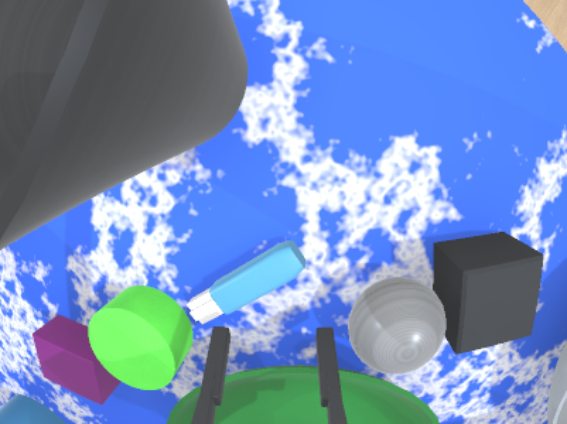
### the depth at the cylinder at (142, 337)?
about 13.2 cm

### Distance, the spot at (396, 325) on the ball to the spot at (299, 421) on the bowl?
about 9.8 cm

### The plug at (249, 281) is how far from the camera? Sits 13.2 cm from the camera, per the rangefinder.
13.2 cm

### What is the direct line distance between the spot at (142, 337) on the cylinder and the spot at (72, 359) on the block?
about 5.4 cm

